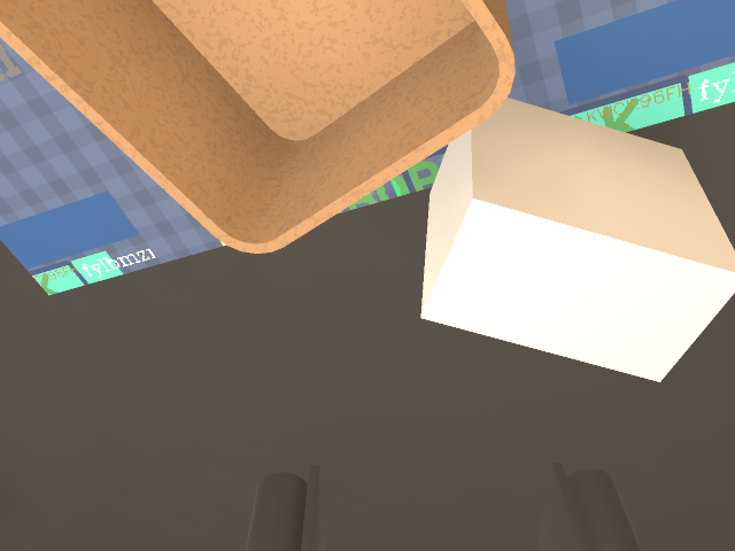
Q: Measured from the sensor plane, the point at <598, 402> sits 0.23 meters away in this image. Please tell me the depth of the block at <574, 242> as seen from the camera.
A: The range from the camera to the block at <574, 242> is 0.129 meters.
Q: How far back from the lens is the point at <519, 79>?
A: The distance from the camera to the point at <519, 79> is 0.162 meters.
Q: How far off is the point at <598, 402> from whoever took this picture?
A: Measured from the camera, the point at <598, 402> is 0.23 meters away.
